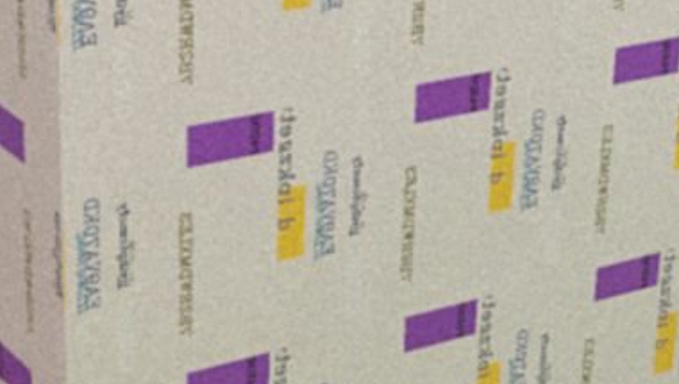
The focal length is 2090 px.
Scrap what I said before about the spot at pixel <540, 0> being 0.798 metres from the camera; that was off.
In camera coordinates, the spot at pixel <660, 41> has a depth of 0.524 metres.
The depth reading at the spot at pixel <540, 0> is 0.498 metres.
